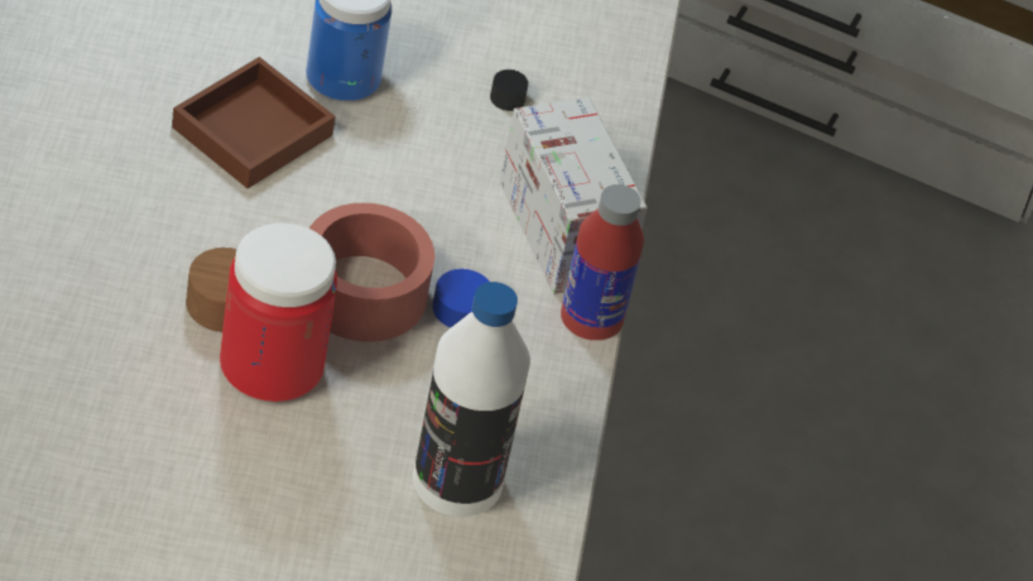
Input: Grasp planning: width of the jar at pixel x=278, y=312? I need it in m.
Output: 0.08 m
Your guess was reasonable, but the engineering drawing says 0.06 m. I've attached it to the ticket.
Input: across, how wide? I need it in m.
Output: 0.06 m
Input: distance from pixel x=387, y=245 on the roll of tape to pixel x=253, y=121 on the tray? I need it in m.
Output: 0.14 m
